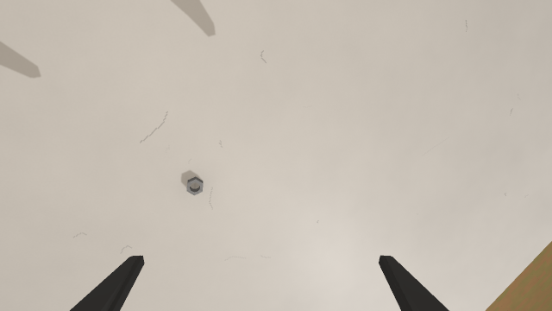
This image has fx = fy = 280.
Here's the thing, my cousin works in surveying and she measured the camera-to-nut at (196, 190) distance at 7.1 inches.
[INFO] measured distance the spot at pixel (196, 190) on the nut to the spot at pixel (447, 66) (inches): 7.9
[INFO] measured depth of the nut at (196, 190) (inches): 7.1
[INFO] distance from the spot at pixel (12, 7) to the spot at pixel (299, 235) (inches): 8.3
